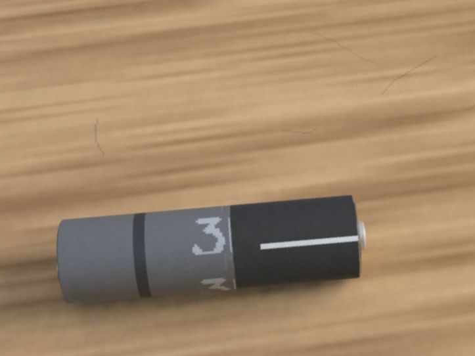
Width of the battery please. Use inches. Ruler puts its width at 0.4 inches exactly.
0.4 inches
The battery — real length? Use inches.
1.5 inches
